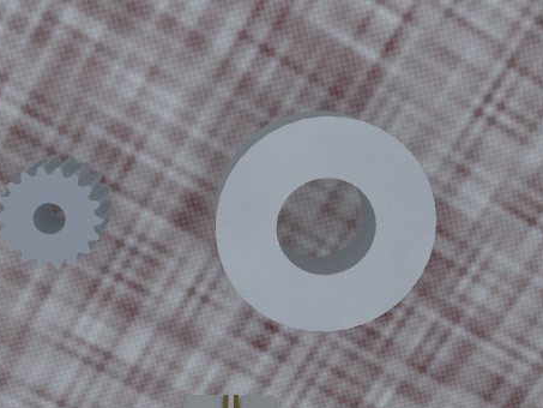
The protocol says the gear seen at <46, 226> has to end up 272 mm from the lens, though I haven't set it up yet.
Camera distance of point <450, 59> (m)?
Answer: 0.229
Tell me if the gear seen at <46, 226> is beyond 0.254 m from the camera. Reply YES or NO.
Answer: NO
